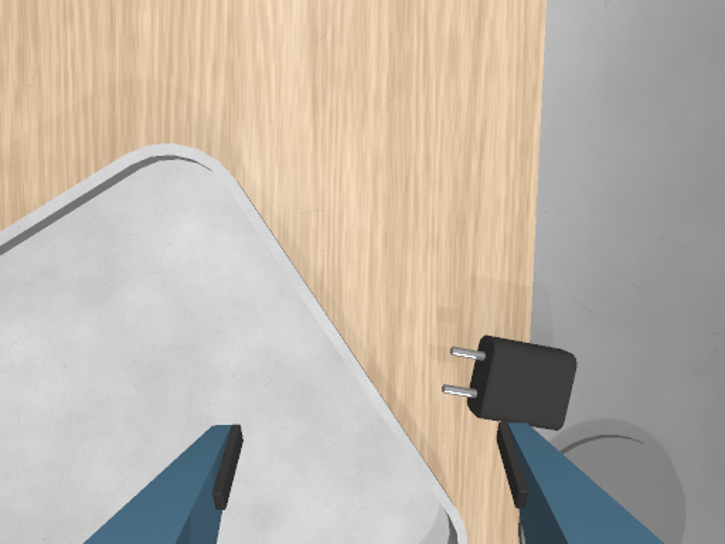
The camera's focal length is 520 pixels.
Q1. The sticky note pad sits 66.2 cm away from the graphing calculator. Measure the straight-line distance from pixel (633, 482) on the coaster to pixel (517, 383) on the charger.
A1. 10 cm.

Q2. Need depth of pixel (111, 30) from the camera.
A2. 23.1 cm.

